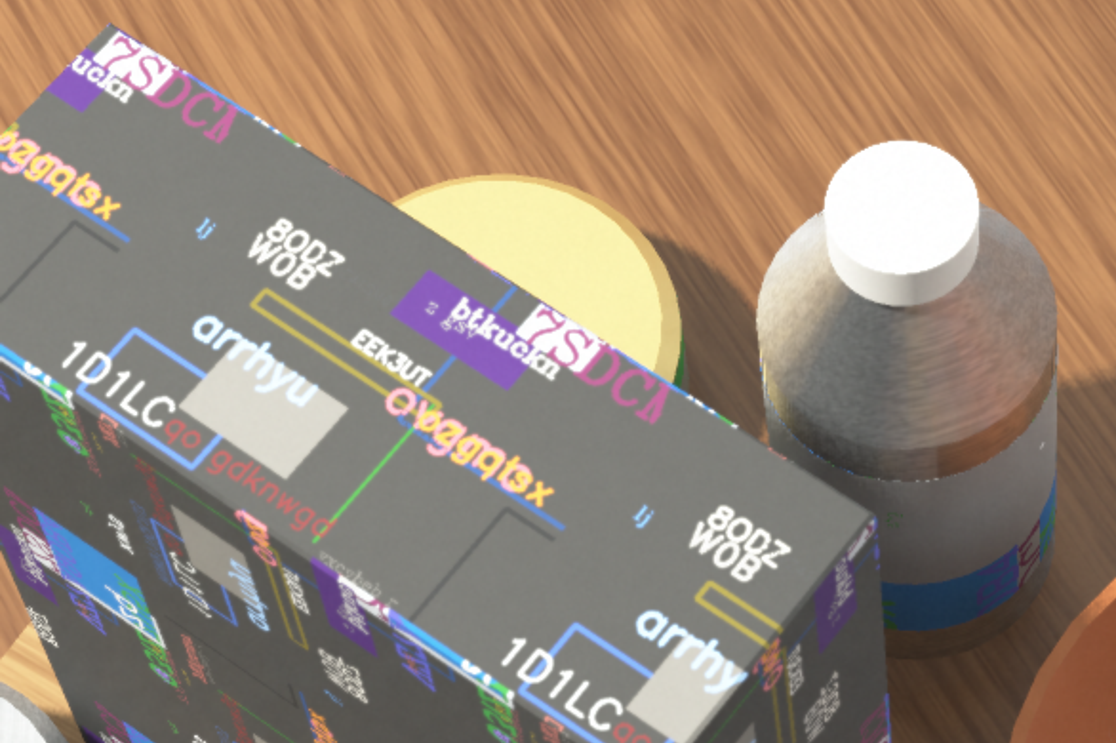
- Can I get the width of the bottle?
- ~6 cm
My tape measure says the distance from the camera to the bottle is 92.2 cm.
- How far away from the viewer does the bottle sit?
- 92.2 cm
